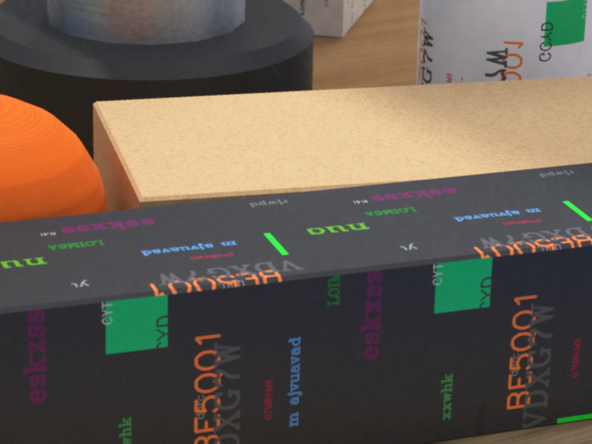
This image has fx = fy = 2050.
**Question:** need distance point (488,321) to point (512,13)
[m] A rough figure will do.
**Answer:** 0.16

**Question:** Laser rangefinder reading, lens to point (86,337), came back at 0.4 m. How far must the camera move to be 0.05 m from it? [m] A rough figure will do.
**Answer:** 0.35

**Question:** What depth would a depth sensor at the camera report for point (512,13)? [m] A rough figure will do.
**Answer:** 0.57

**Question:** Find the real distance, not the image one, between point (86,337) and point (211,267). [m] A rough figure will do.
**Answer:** 0.03

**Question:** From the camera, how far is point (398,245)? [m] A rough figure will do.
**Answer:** 0.43

